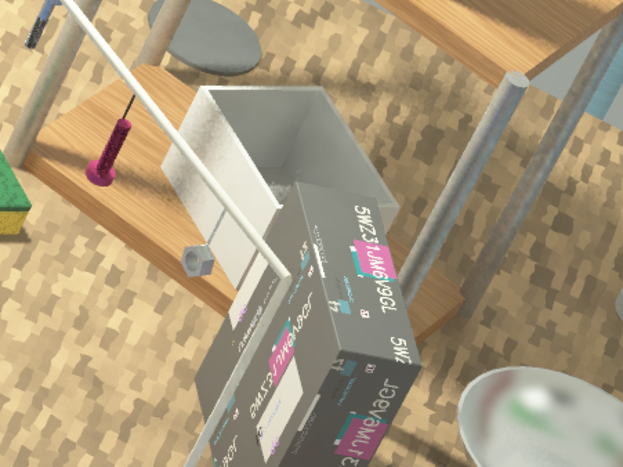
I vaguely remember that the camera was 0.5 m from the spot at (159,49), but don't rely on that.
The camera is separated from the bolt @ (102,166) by 3.64 m.
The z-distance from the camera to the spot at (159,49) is 4.29 m.
